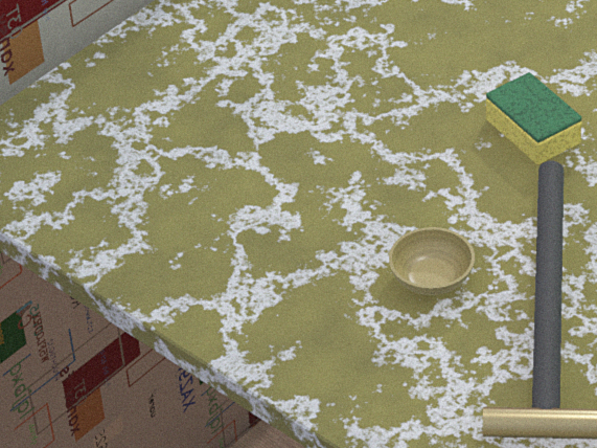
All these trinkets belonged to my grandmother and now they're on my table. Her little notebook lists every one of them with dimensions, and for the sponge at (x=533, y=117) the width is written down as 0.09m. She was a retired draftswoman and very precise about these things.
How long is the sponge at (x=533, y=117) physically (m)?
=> It's 0.13m long.
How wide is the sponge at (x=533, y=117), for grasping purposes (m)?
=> 0.09m
